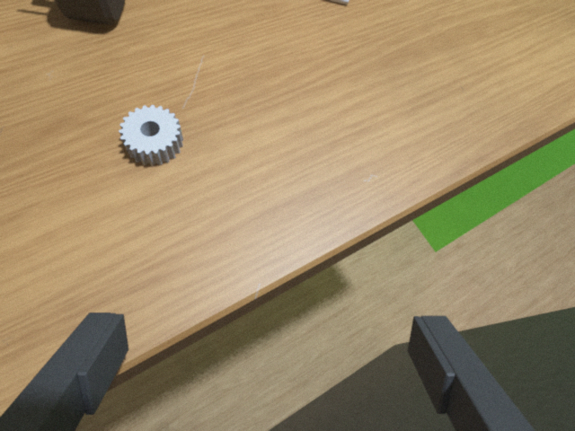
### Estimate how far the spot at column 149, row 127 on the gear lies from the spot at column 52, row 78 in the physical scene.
2.1 inches.

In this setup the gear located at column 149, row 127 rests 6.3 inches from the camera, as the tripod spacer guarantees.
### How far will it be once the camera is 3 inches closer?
3.3 inches.

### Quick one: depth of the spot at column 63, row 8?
6.8 inches.

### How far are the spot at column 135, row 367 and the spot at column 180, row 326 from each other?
0.8 inches.

